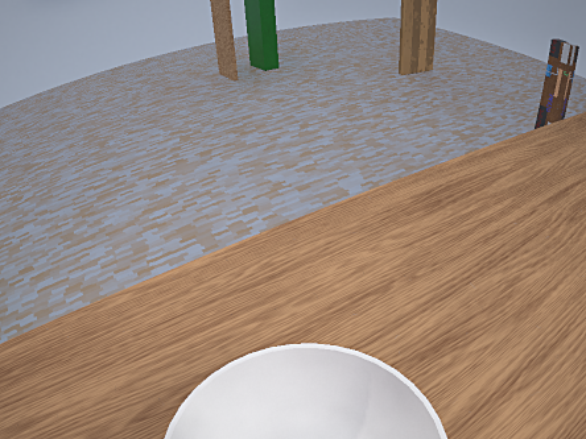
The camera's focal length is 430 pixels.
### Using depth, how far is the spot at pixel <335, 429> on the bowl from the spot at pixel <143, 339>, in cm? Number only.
14.1

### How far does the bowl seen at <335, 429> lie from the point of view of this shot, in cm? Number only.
20.9

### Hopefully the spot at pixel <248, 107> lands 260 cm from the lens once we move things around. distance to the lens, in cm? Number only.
267

